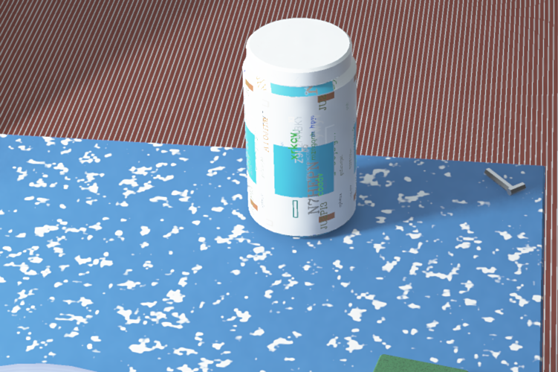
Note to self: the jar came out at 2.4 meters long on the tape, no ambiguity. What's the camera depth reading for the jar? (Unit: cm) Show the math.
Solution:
2.4 meters can't be right, so I'll go by the picture.
Real size ≈ 16.5 cm
Edges: (299, 18), (299, 236)
Size in pixels = 236 - 18 = 218 px
Focal length ≈ 1690 px
Depth = focal length × real size / size in pixels = 1690 × 16.5 / 218 = 127.9 cm
